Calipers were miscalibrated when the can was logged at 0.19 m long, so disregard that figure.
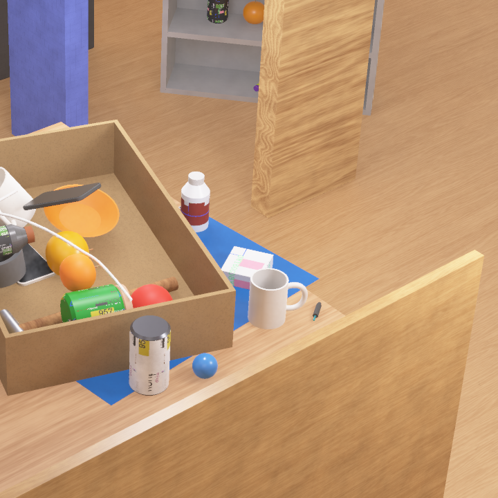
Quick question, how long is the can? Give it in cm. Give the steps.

Depth ≈ 262.4 cm
Edges: (148, 395), (150, 315)
Apparent size = √((150 − 148)² + (395 − 315)²) = 80 px
Focal length ≈ 1610 px
Actual size = depth × apparent size / focal length = 262.4 × 80 / 1610 = 13.0 cm
